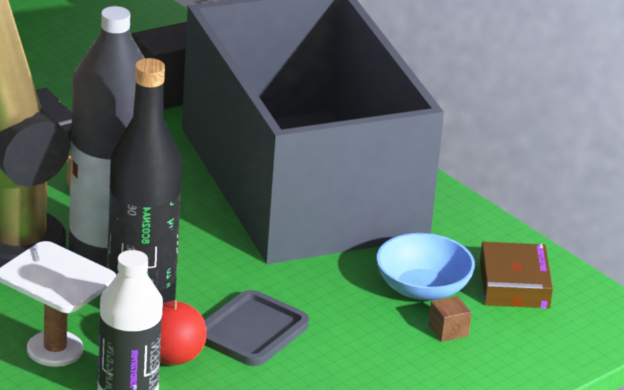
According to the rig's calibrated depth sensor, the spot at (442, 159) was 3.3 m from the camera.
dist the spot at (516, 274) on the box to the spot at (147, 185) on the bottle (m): 0.4
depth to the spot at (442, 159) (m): 3.3
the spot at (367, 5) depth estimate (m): 3.3
